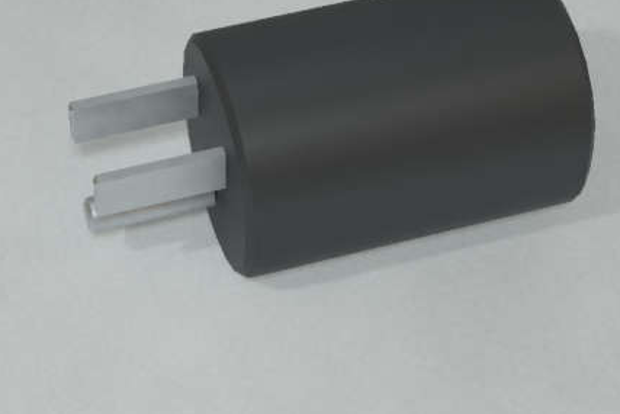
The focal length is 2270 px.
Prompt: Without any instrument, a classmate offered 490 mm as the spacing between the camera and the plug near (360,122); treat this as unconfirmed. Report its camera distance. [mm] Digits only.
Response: 280

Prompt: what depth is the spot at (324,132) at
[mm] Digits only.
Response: 279

